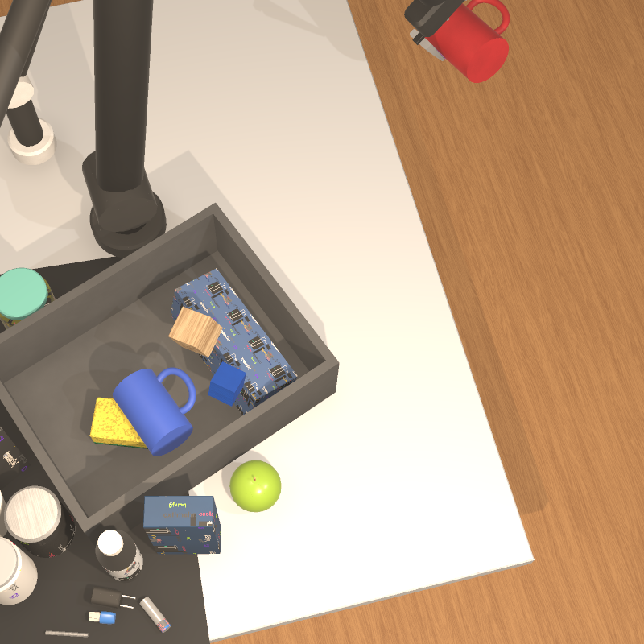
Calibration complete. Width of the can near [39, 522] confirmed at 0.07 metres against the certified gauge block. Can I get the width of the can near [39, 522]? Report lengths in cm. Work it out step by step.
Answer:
Physical size = 7.0 cm (given)
No estimate is needed, so the answer is 7.0 cm.
